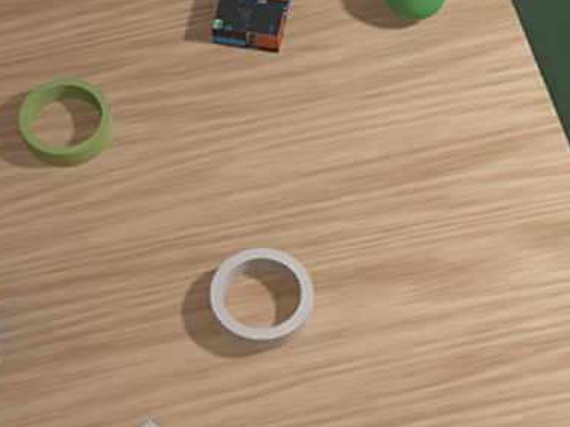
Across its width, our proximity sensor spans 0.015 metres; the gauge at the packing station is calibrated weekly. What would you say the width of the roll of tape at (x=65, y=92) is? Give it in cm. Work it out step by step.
Distance from the camera ≈ 148.9 cm
Opposite edges: (20, 122), (112, 122)
Size in pixels = 112 - 20 = 92 px
Focal length ≈ 1470 px
True size = distance from the camera × size in pixels / focal length = 148.9 × 92 / 1470 = 9.3 cm
